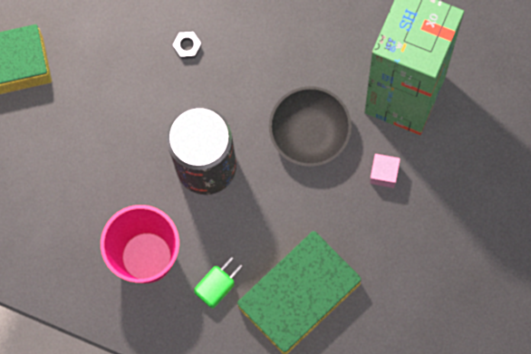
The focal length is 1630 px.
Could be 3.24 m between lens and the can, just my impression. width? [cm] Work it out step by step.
Depth ≈ 164.0 cm
Opposite edges: (172, 160), (232, 141)
Size in pixels = sqrt((232 - 172)^2 + (160 - 141)^2) = 63 px
True size = depth * size in pixels / focal length = 164.0 * 63 / 1630 = 6.3 cm
